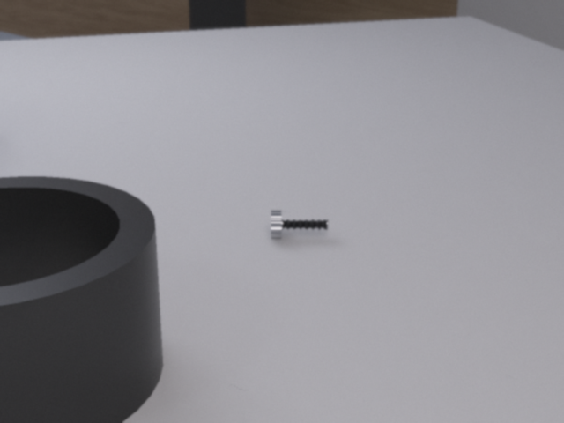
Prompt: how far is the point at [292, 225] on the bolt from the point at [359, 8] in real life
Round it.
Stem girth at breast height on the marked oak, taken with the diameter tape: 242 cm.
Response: approximately 317 cm

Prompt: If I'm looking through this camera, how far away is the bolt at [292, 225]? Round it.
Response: approximately 38 cm

